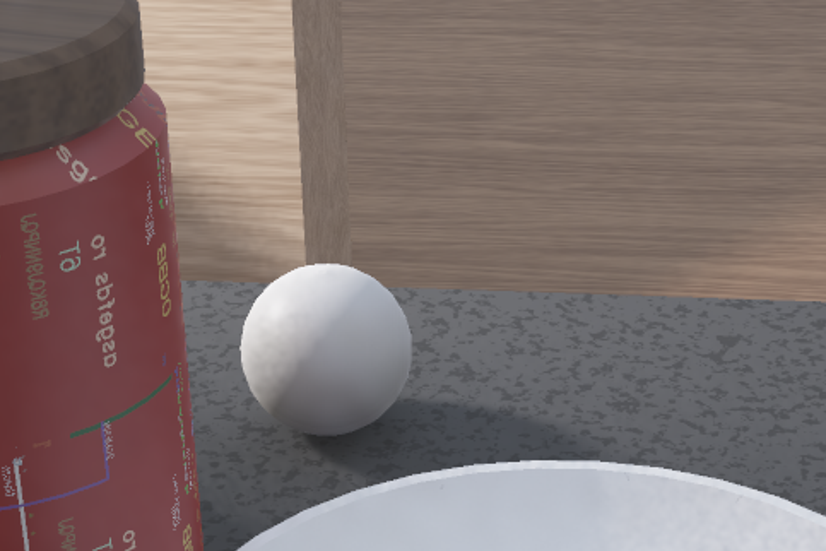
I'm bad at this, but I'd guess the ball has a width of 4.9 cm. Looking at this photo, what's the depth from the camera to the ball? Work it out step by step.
True size ~ 3.7 cm
Edges: (266, 289), (386, 409)
Apparent size = sqrt((386 - 266)**2 + (409 - 289)**2) = 170 px
Focal length ~ 2160 px
Depth = focal length * true size / apparent size = 2160 * 3.7 / 170 = 47.0 cm
